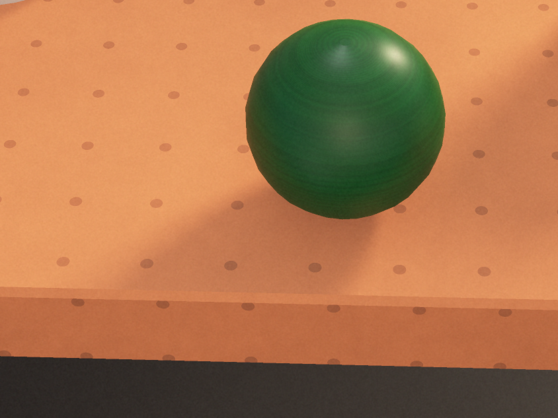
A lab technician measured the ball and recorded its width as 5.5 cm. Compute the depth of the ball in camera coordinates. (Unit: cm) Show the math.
Real size: about 5.5 cm, as given
Edges: (246, 119), (445, 119)
Size in the image = 445 - 246 = 199 px
Focal length: about 1650 px
Distance = focal length * real size / size in the image = 1650 * 5.5 / 199 = 45.6 cm
